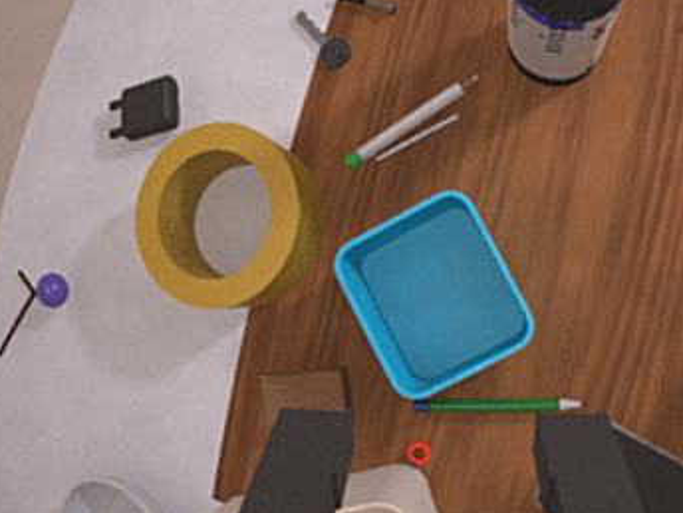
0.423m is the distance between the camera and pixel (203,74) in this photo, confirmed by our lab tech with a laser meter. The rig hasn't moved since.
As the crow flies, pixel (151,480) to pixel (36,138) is 0.301m.
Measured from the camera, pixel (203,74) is 0.423m away.
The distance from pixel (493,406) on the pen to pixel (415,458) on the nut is 0.061m.
